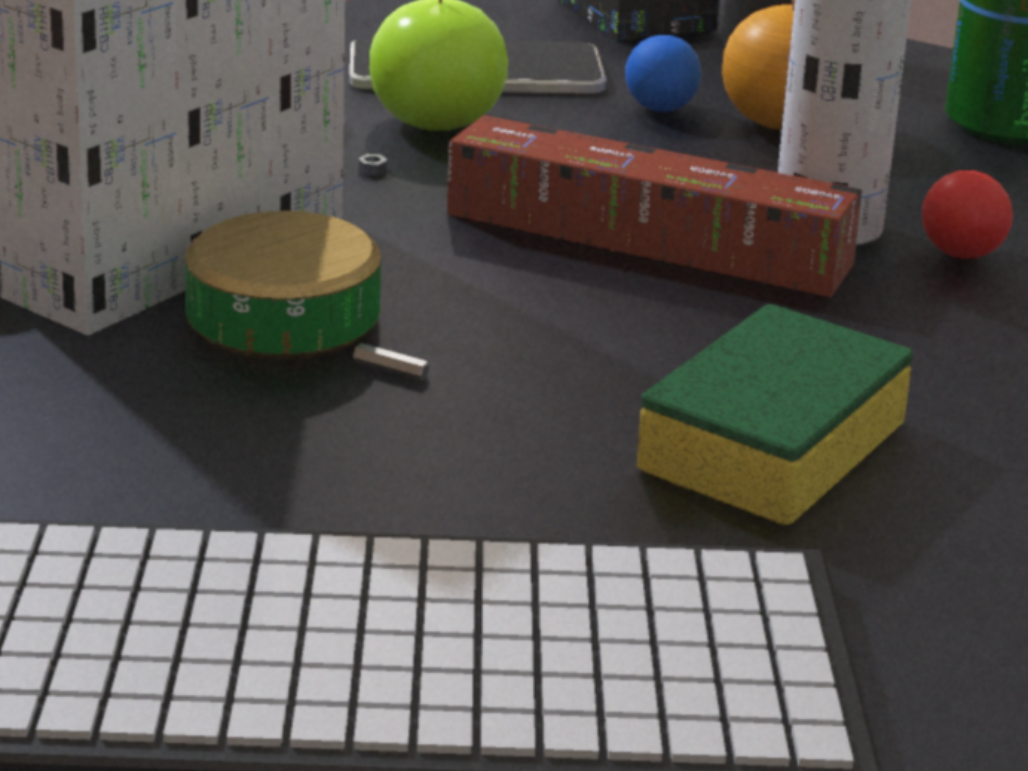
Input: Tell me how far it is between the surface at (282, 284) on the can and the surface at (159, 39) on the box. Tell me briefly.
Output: 0.117 m
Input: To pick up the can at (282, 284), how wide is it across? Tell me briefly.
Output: Looks like 0.082 m.
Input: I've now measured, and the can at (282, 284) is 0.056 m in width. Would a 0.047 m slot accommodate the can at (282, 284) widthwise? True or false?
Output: False
